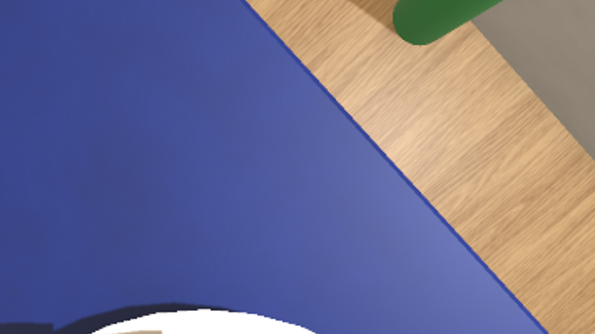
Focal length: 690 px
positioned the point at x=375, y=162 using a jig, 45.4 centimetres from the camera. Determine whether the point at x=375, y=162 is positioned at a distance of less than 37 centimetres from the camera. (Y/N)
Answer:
N
